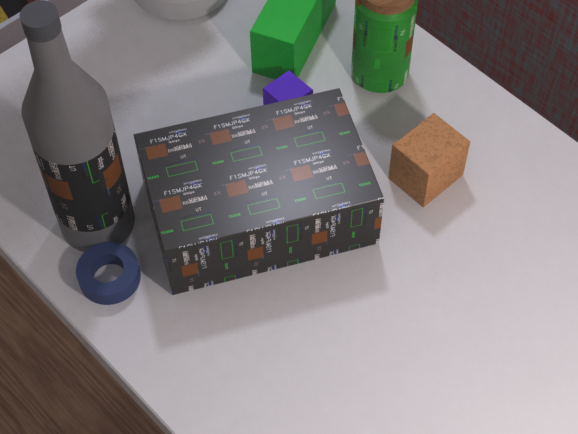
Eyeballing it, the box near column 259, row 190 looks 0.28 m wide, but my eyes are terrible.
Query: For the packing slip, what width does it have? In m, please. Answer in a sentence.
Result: I'd put it at 0.215 m.
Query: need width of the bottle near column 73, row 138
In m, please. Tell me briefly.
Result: Something like 0.073 m.
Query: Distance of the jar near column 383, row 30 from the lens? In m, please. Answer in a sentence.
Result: It's about 1.107 m away.
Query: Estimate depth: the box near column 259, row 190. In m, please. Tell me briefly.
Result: Roughly 1.023 m.
